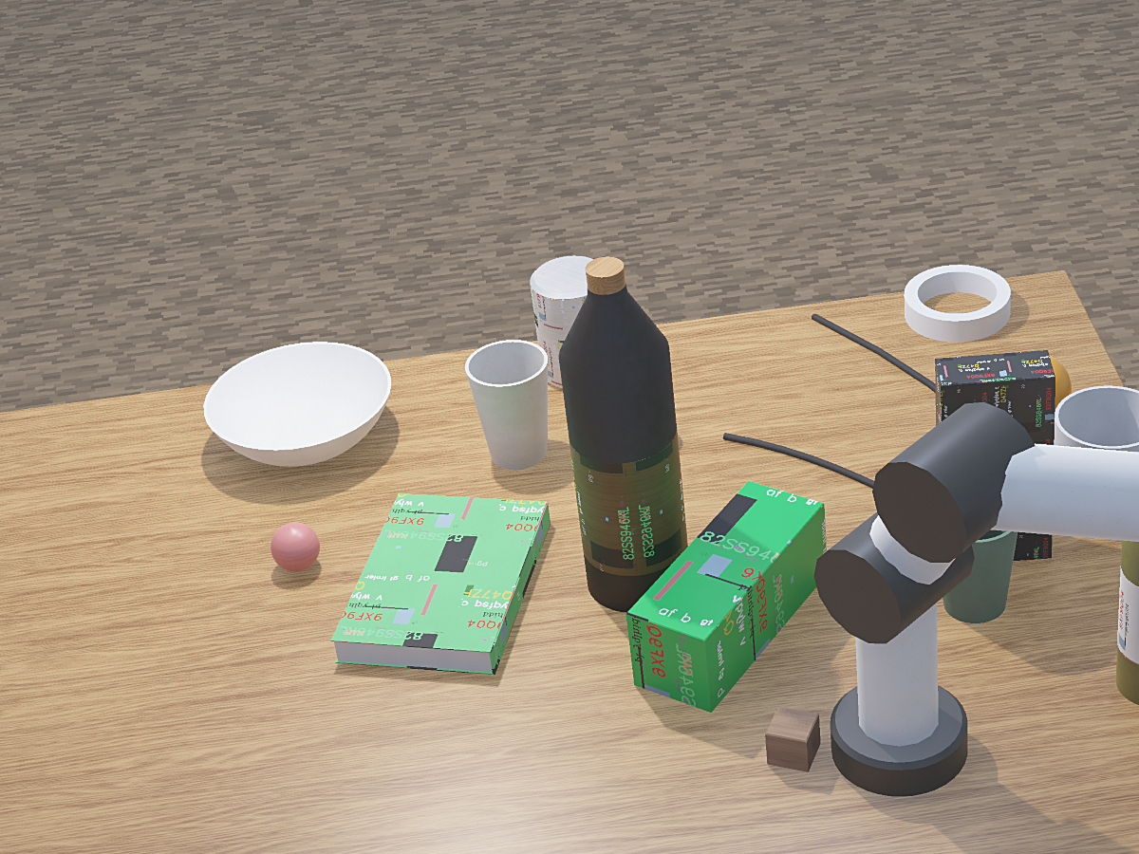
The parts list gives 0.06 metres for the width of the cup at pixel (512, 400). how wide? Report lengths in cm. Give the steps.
Physical size = 6.0 cm (given)
There's nothing to calculate: the width is 6.0 cm.
